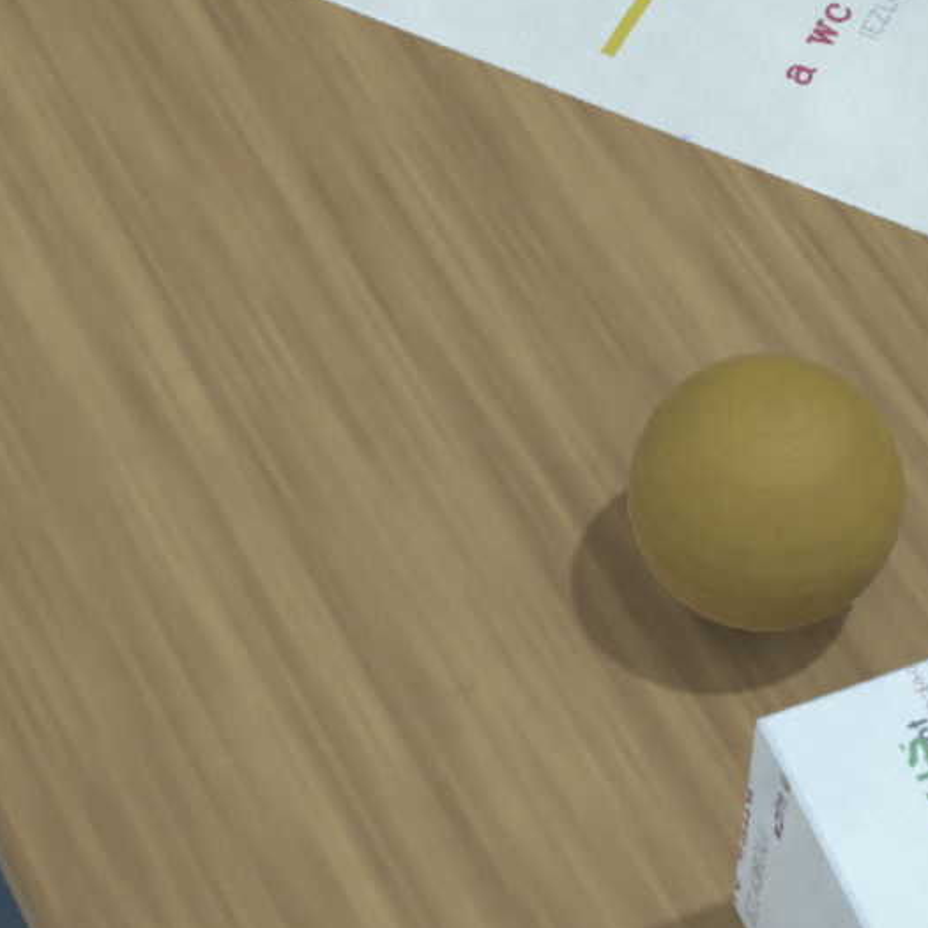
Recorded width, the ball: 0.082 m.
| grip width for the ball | 0.082 m |
